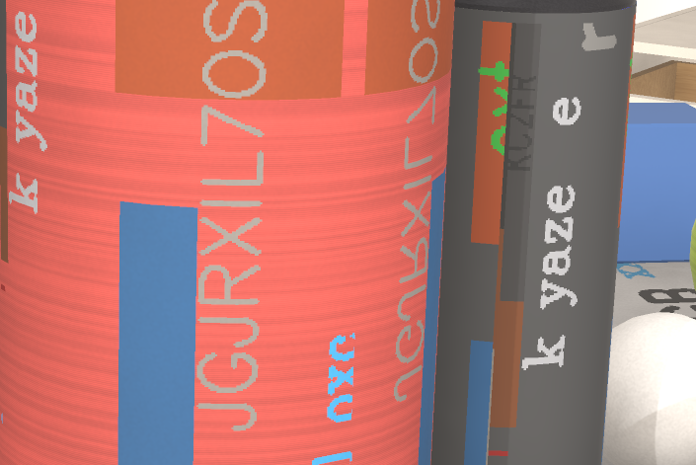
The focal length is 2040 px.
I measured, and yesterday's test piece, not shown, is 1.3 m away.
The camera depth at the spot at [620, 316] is 0.66 m.
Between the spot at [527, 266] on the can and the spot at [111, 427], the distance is 0.11 m.
